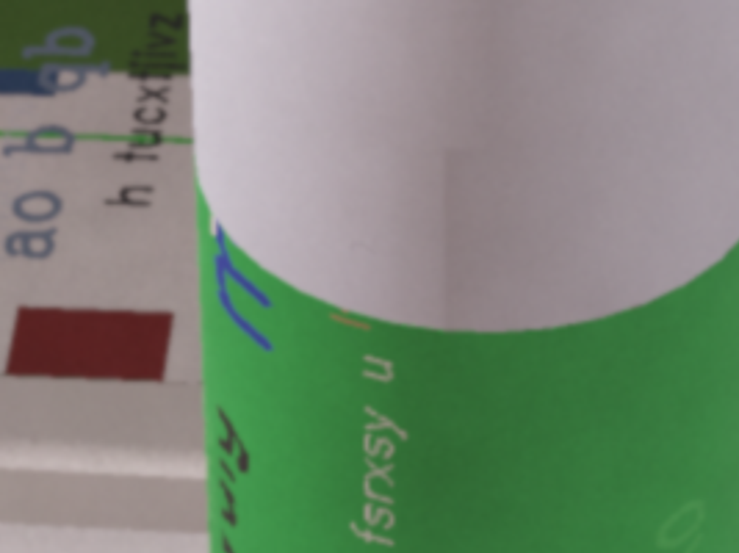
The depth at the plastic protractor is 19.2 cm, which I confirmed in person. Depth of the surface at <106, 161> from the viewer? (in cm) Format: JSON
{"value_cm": 71}
